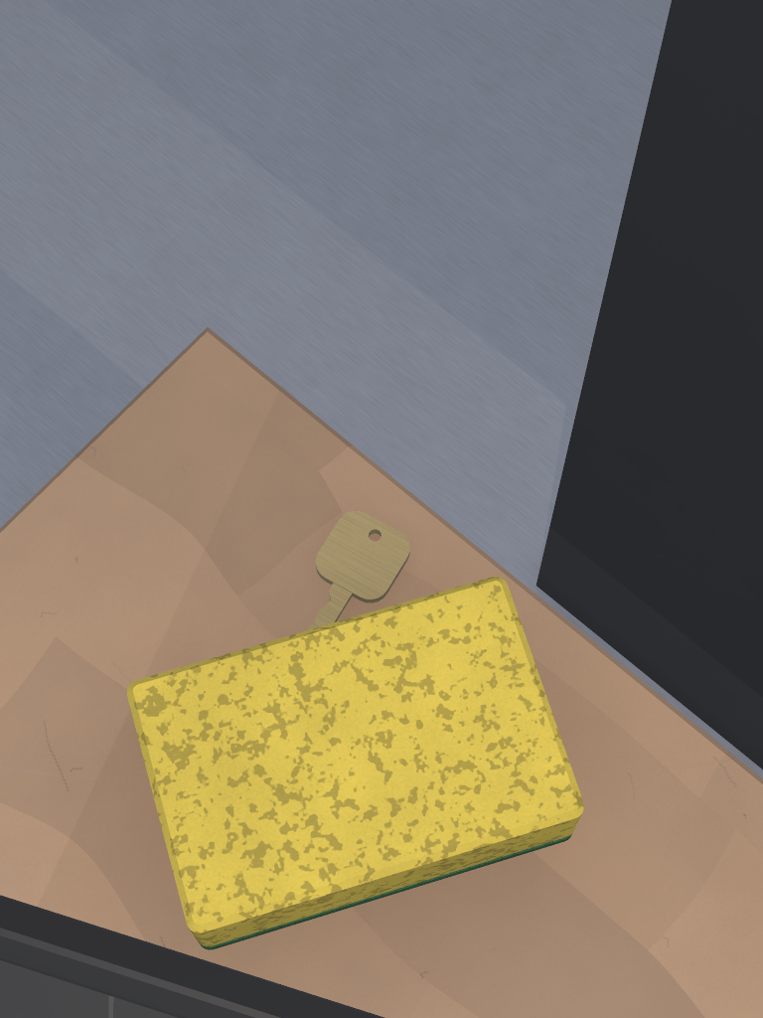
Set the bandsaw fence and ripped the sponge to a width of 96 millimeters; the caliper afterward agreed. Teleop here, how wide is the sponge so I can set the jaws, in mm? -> 96 millimeters
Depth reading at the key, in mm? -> 681 millimeters
